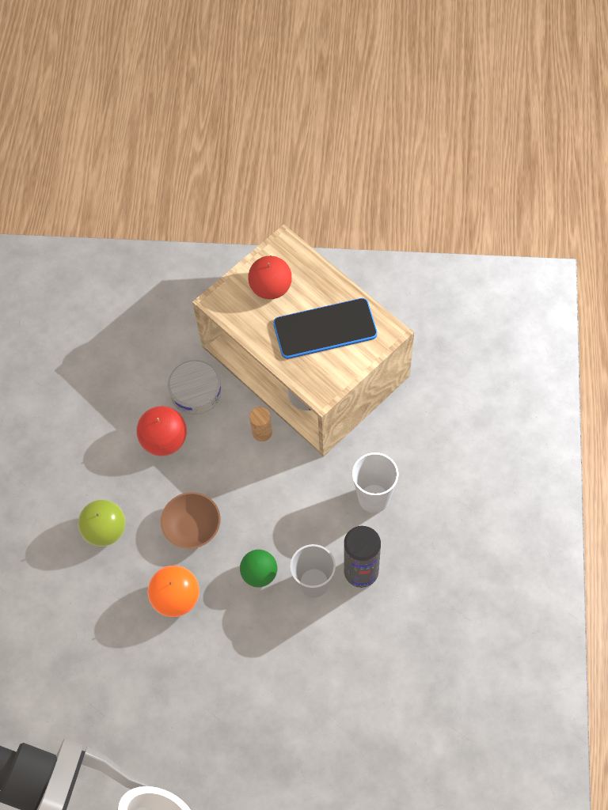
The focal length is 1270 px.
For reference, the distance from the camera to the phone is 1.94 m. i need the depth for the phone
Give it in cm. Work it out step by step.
Depth = 194.0 cm (from the question)
Answer: 194.0 cm
